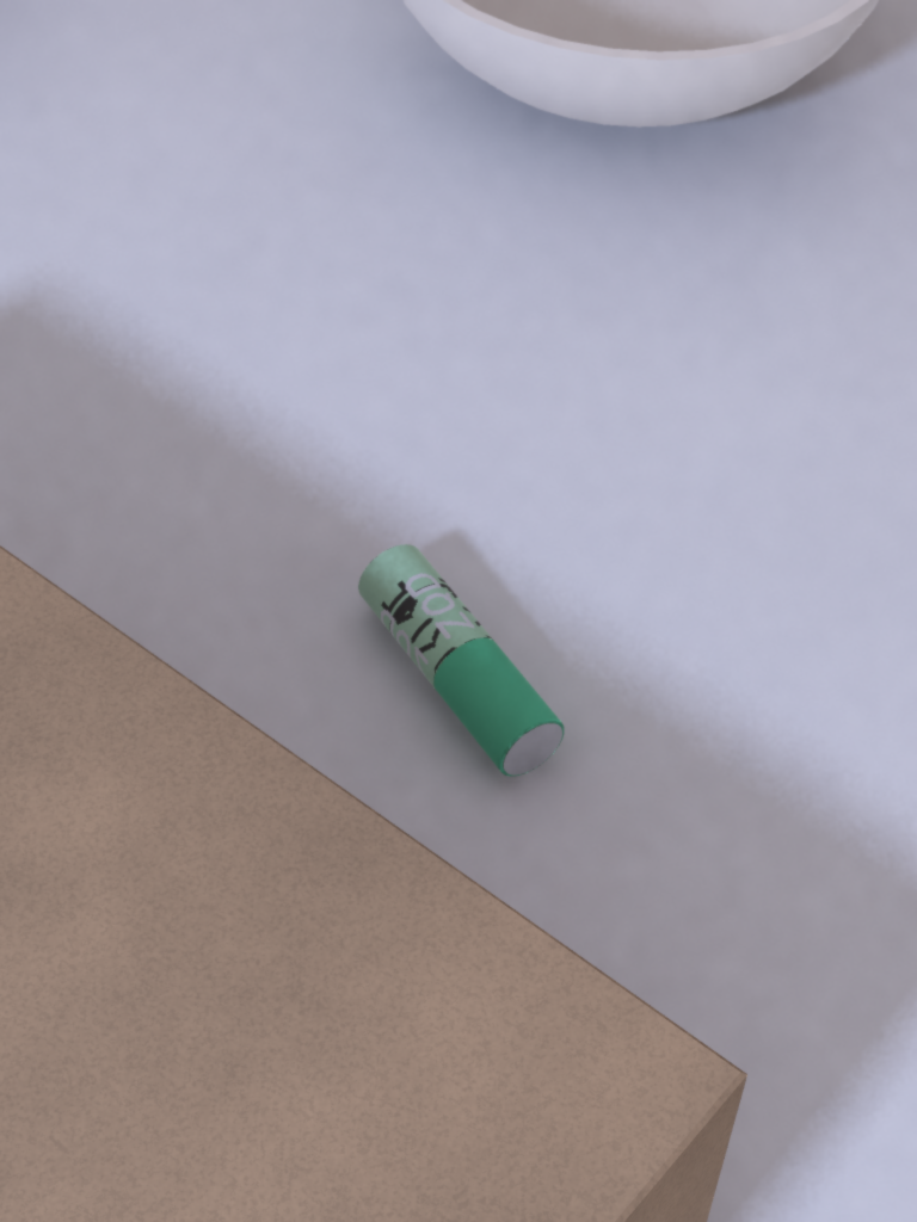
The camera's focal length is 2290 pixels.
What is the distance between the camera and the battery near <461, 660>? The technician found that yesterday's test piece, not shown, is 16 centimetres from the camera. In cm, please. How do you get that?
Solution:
Physical size ≈ 5.1 cm
Edge pixels: (378, 556), (543, 762)
Apparent size = √((543 − 378)² + (762 − 556)²) = 264 px
Distance = focal length × physical size ÷ apparent size = 2290 × 5.1 ÷ 264 = 44.2 cm
